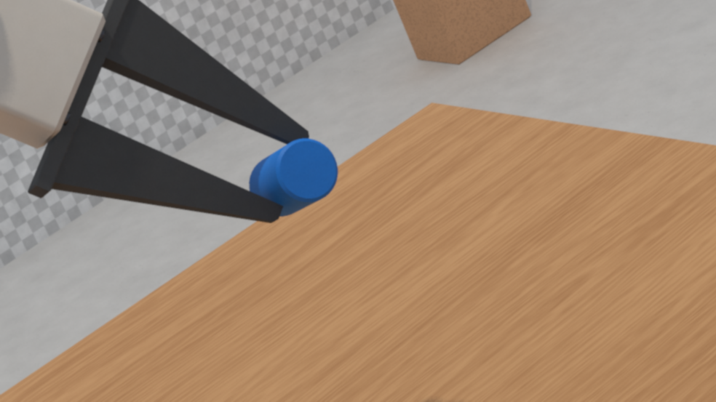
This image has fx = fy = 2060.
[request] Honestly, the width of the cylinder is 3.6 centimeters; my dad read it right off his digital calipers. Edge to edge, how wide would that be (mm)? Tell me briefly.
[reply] The stated value is 36 mm.
